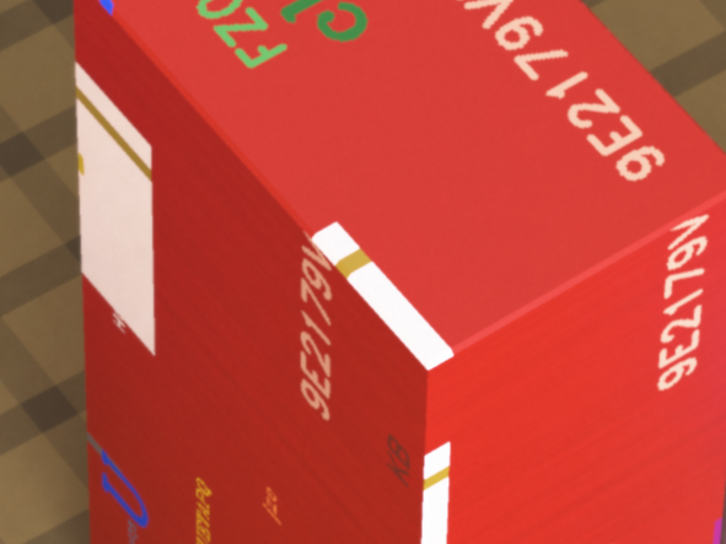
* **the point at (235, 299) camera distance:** 111 centimetres
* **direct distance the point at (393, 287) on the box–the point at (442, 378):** 1.6 centimetres
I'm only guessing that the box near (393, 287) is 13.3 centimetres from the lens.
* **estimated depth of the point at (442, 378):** 106.1 centimetres
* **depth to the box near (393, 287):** 106.4 centimetres
